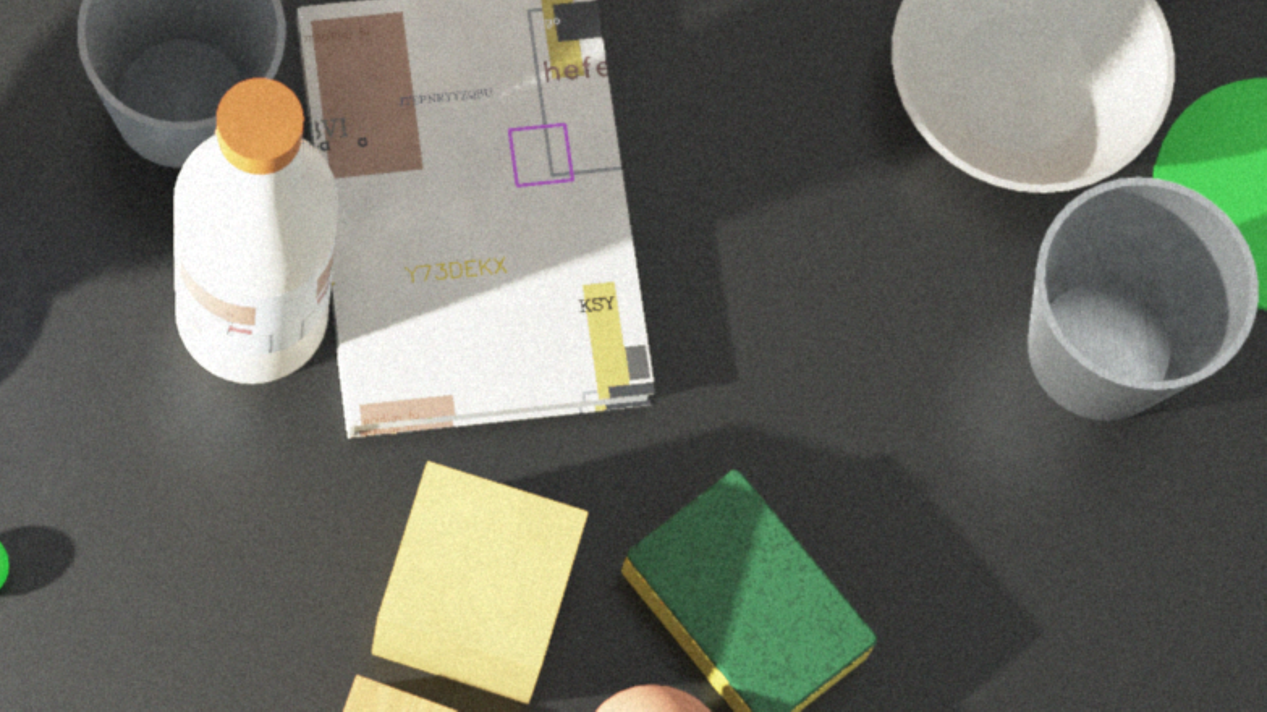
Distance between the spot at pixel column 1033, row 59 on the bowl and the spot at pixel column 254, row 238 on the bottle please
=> About 0.37 m
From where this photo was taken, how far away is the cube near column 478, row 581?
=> About 1.66 m
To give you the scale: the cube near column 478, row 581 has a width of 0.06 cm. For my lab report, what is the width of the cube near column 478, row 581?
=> About 0.06 m, going by the photo. Is 0.06 cm a typo?
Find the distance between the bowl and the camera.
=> About 1.79 m
